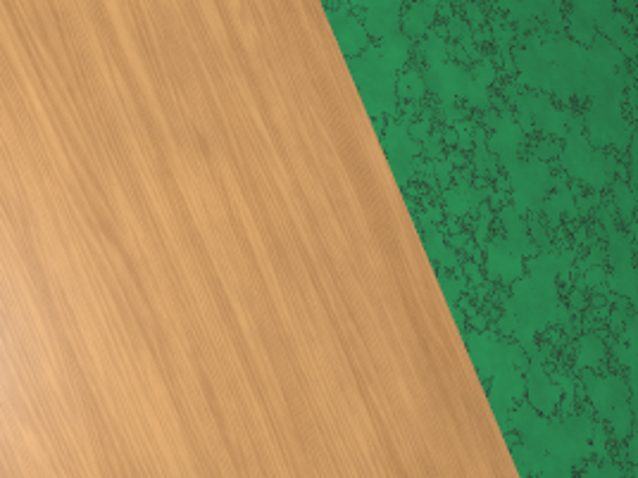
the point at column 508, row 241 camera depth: 1485 mm
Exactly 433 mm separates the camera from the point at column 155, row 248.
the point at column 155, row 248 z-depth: 433 mm
